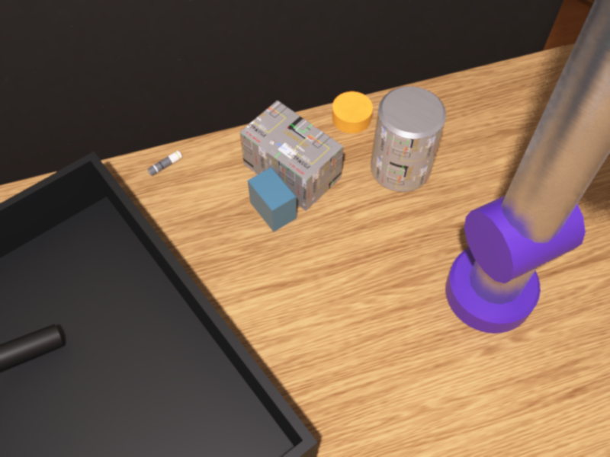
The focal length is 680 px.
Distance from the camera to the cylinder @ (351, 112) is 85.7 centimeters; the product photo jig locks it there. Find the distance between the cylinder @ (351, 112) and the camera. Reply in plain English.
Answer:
The cylinder @ (351, 112) has a depth from the camera of 85.7 centimeters.
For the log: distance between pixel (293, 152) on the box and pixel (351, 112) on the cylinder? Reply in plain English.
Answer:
The 3D distance between pixel (293, 152) on the box and pixel (351, 112) on the cylinder comes to 12.7 centimeters.
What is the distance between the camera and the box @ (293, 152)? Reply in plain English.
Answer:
The camera sees the box @ (293, 152) at a depth of 77.1 centimeters.
